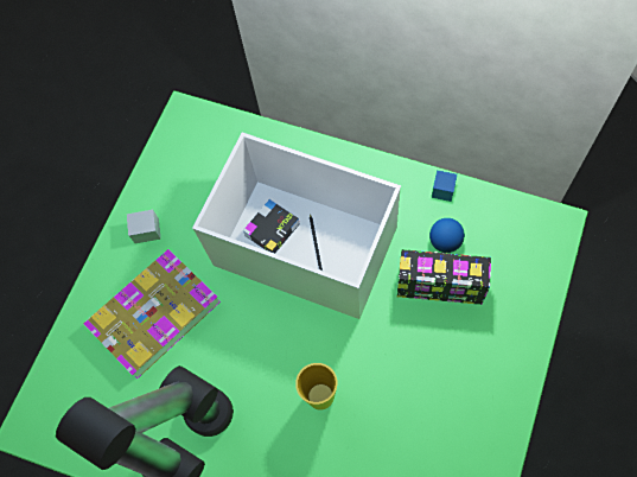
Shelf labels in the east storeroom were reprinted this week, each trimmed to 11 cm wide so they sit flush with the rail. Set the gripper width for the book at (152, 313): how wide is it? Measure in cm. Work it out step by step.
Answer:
Depth: about 128.5 cm
Edges: (110, 351), (193, 274)
Size in the image = sqrt((193 - 110)^2 + (351 - 274)^2) = 113 px
Focal length: about 710 px
Real size = depth * size in the image / focal length = 128.5 * 113 / 710 = 20.5 cm
